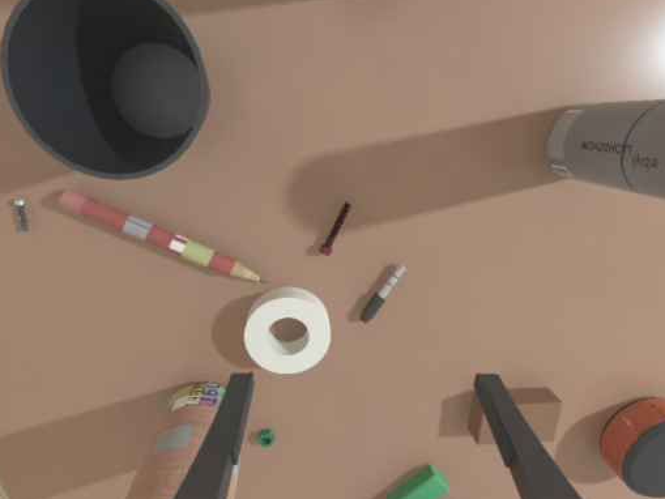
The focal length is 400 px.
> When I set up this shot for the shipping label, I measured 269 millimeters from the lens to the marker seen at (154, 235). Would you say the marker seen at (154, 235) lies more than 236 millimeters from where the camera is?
Yep
